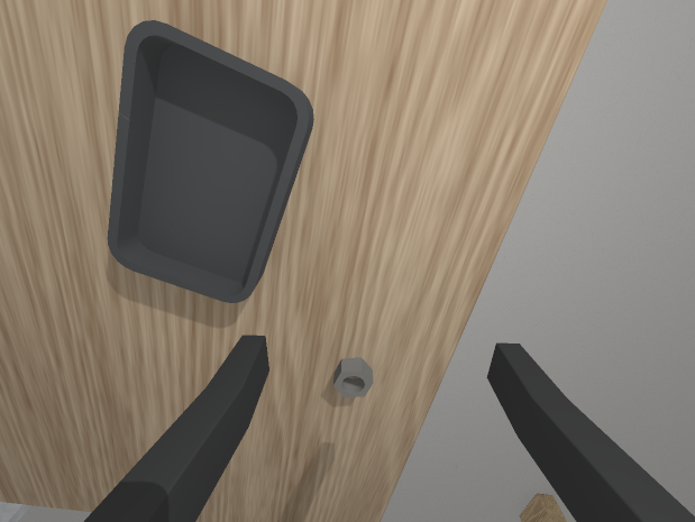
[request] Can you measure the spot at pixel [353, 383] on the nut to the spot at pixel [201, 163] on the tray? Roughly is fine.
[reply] 18 cm
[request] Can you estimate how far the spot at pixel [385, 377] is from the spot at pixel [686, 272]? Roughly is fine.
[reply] 154 cm
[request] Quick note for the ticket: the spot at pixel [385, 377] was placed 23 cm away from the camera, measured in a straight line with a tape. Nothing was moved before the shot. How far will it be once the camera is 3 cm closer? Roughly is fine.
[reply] 20 cm
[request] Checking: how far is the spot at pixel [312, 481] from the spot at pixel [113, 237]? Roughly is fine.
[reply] 27 cm
